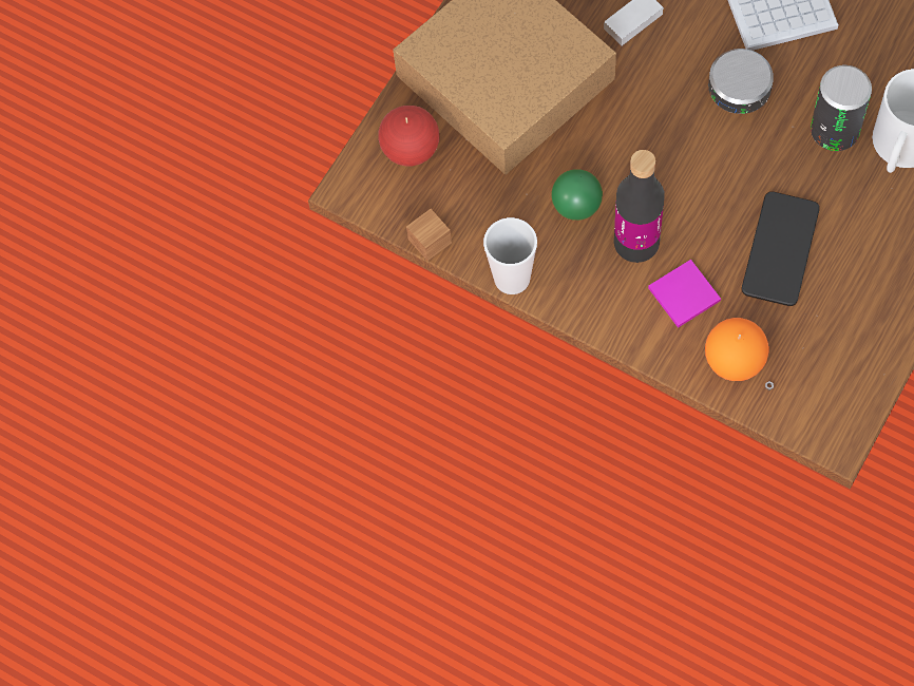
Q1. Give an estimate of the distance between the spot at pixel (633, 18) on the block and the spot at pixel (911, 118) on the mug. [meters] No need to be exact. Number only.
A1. 0.4

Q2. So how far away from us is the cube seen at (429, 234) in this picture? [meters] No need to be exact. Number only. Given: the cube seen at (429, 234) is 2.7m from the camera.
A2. 2.7

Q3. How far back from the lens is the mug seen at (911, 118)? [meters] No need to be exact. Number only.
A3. 2.8

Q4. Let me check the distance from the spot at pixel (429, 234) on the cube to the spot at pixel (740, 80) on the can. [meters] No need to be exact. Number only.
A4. 0.5

